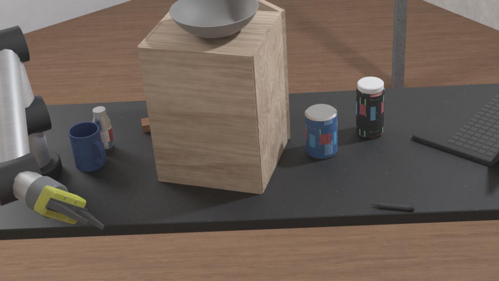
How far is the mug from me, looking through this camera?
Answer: 1.86 m
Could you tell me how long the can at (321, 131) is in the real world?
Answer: 0.13 m
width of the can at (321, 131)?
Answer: 0.07 m
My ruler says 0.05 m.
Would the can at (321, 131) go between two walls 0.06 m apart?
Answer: yep
